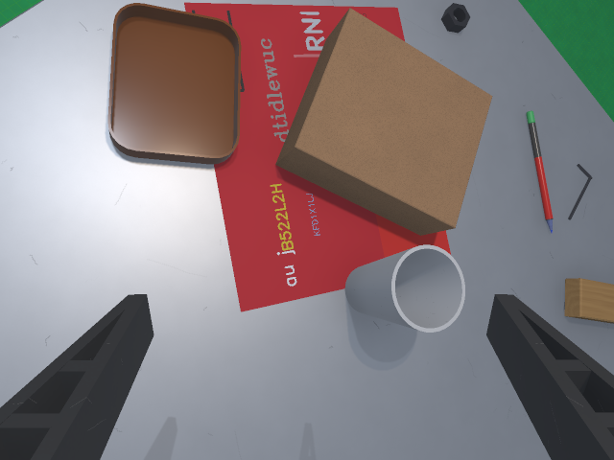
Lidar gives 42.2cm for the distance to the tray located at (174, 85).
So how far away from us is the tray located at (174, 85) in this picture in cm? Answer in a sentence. Along the camera's viewing axis, the tray located at (174, 85) is 42.2 cm out.
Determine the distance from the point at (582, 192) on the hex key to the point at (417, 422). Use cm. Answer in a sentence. Going straight from the point at (582, 192) on the hex key to the point at (417, 422) covers 35.8 cm.
